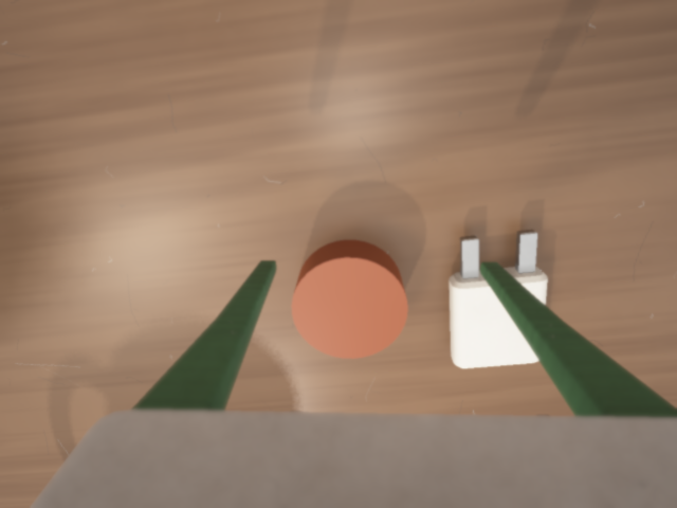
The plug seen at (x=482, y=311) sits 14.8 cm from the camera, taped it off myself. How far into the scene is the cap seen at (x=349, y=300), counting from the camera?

The camera sees the cap seen at (x=349, y=300) at a depth of 14.2 cm.

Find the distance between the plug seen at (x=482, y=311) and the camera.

The plug seen at (x=482, y=311) sits 14.8 cm from the camera.

